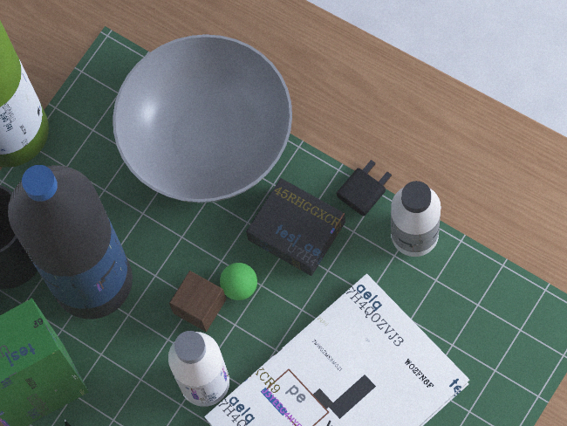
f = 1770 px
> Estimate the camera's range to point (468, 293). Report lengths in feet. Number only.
6.2
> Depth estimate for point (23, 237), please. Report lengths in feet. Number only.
5.5
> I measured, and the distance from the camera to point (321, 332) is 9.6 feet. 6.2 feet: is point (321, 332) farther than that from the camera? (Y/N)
Y
